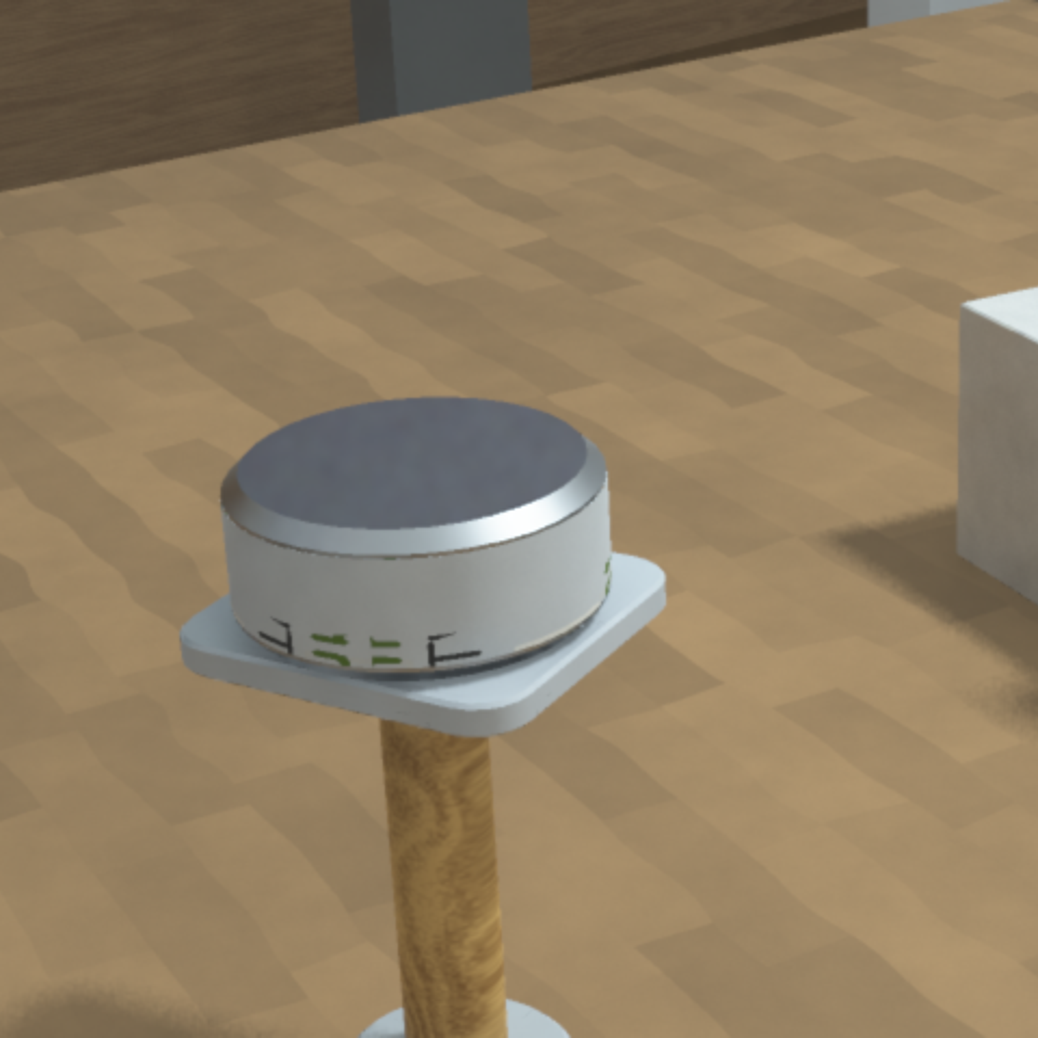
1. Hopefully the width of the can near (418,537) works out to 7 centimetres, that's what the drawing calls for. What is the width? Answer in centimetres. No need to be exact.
8
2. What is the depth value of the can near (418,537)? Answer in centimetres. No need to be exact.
55
